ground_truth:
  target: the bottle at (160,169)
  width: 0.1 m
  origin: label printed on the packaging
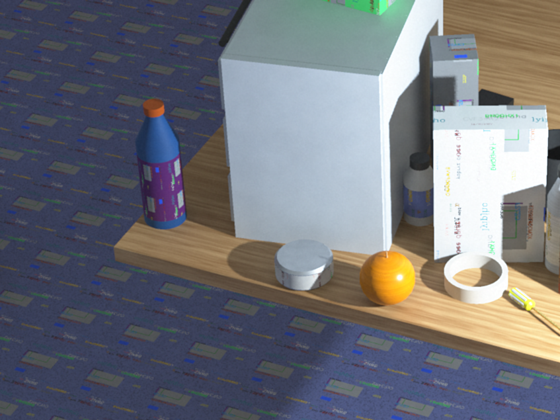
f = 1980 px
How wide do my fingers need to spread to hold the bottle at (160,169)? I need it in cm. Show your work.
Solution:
Physical span = 10.0 cm (from the question)
Answer: 10.0 cm
